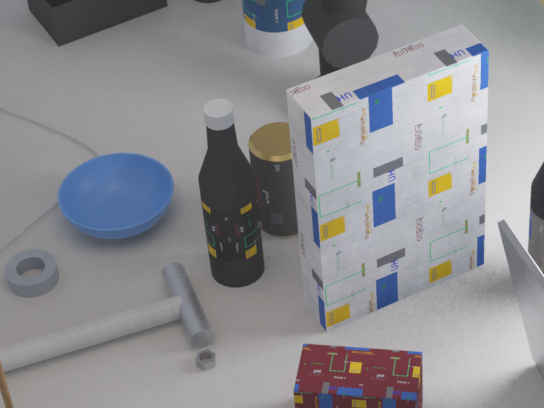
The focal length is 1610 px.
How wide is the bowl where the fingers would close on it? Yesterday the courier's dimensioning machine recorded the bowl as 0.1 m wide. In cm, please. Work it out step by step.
Physical size ≈ 10.0 cm (from the question)
Answer: 10.0 cm
